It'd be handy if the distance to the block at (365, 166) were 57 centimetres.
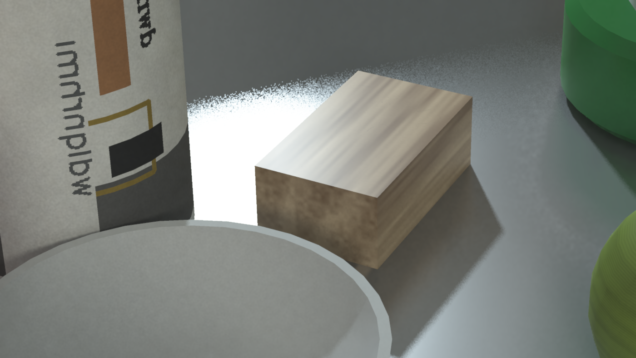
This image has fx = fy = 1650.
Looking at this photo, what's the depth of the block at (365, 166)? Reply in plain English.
That's 46.9 centimetres.

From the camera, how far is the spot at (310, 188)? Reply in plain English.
Depth: 46.4 centimetres.

